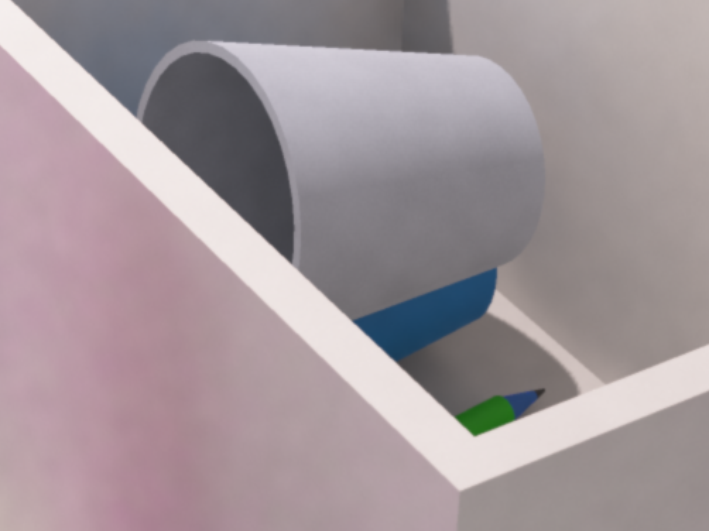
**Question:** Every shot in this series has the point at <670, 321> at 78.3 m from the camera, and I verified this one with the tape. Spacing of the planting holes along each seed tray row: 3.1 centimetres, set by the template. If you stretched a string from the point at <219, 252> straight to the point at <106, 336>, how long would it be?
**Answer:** 7.4 centimetres

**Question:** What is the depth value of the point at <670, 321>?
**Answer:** It looks closer to 78.3 centimetres, so I'd double-check that 78.3 m.

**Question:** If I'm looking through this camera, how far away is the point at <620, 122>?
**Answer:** 77.4 centimetres

